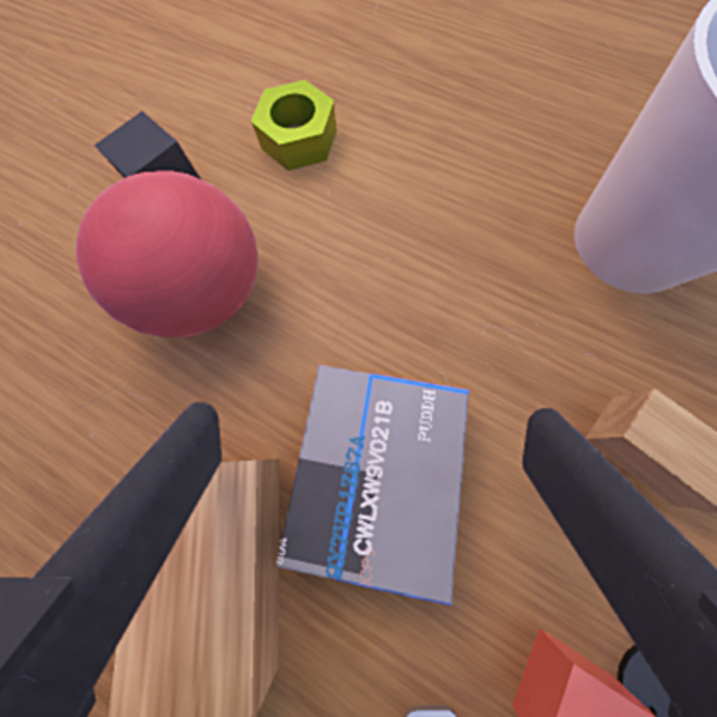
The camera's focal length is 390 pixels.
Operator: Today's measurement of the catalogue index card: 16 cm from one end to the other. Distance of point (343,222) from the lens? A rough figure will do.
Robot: approximately 19 cm
